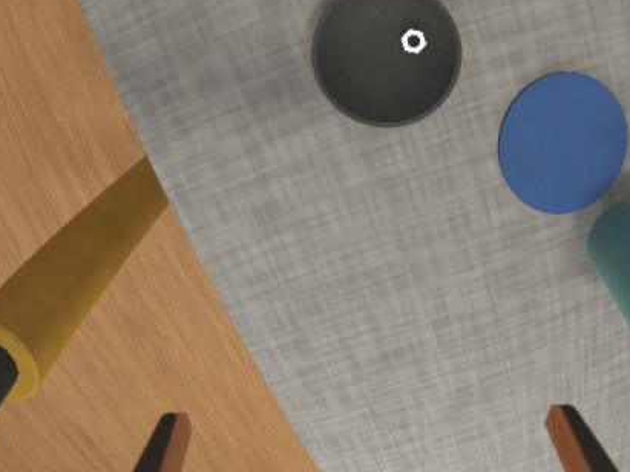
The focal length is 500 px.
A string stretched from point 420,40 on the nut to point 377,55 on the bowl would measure 2.8 cm.
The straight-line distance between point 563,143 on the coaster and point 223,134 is 22.6 cm.
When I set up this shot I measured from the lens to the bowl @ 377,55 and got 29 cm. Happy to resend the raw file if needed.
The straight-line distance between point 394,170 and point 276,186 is 7.8 cm.
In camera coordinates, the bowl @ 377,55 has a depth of 29 cm.
